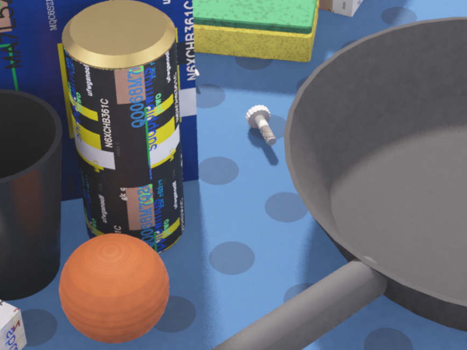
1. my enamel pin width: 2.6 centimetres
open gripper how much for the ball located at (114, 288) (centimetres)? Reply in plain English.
About 5.2 centimetres across.
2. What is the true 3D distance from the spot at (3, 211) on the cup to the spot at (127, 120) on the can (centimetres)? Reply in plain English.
~7.1 centimetres
